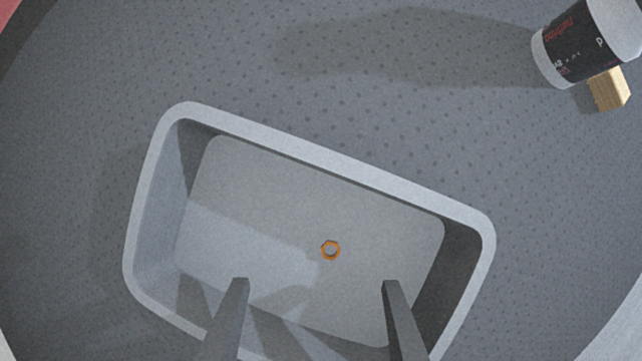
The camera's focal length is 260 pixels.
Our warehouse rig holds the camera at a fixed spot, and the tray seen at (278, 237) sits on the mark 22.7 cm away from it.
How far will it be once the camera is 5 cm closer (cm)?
17.7 cm

